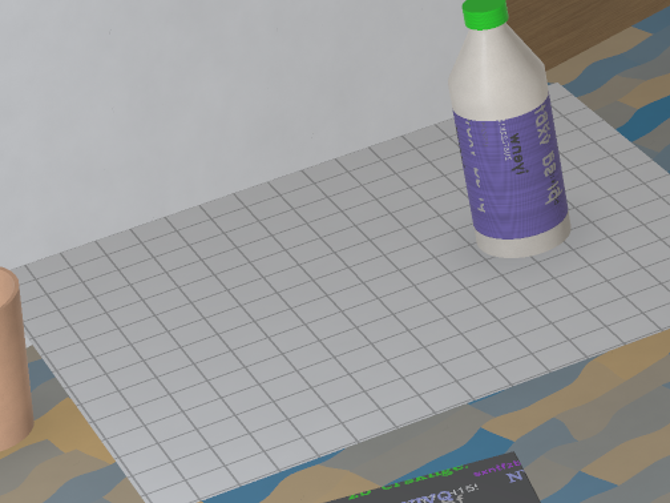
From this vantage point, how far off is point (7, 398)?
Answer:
roughly 224 centimetres
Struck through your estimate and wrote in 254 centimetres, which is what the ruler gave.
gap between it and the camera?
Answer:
254 centimetres
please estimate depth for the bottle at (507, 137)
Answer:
roughly 263 centimetres
